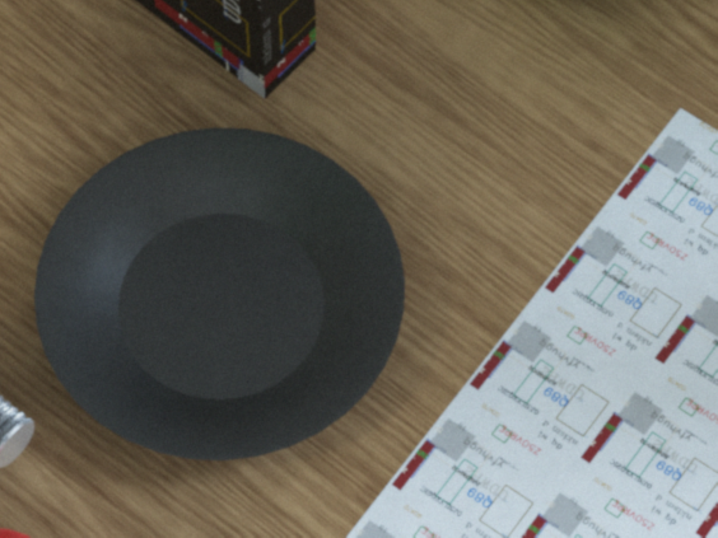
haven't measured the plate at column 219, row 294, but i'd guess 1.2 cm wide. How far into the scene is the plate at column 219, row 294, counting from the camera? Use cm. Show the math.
Actual span ~ 16.3 cm
Edge pixels: (35, 293), (404, 293)
Span in the image = 404 - 35 = 369 px
Focal length ~ 2600 px
Depth = focal length * actual span / span in the image = 2600 * 16.3 / 369 = 114.9 cm
